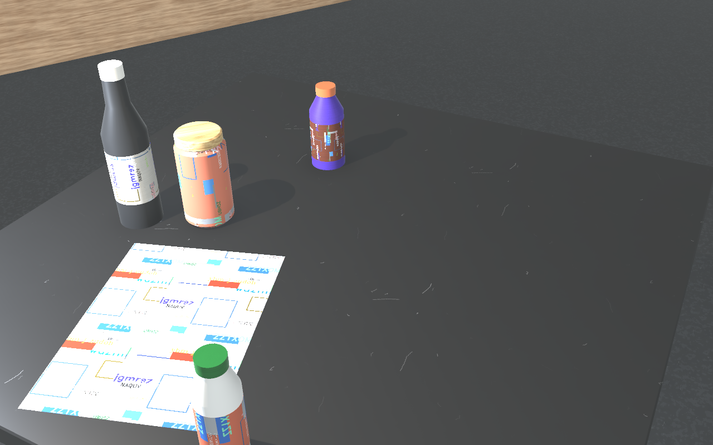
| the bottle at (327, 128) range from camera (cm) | 113.4 |
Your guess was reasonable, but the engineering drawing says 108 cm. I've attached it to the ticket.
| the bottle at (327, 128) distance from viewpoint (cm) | 108 |
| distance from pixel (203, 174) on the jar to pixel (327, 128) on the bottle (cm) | 21.6 |
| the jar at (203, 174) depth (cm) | 94.4 |
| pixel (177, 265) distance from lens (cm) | 92.9 |
